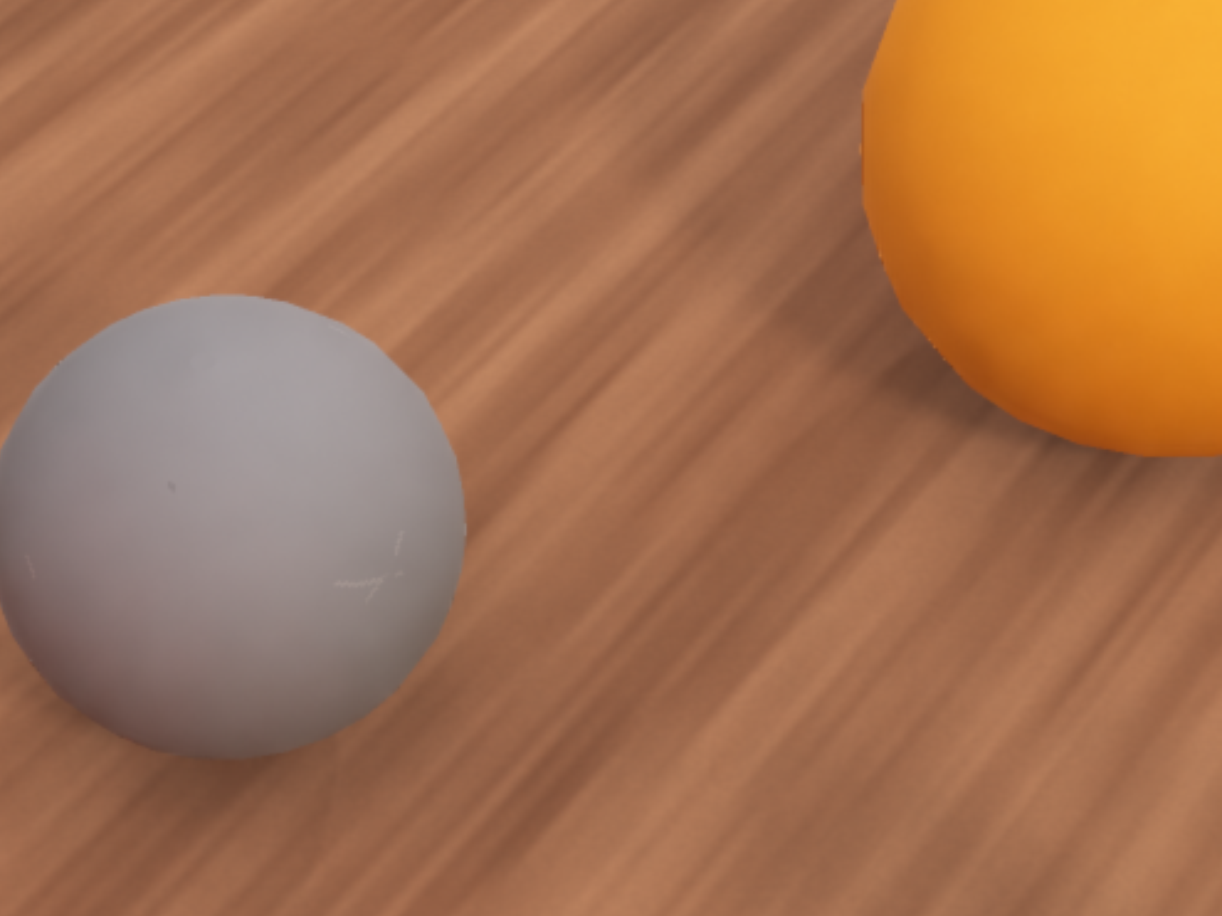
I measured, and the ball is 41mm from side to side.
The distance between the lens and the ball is 283mm.
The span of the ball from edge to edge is 41mm.
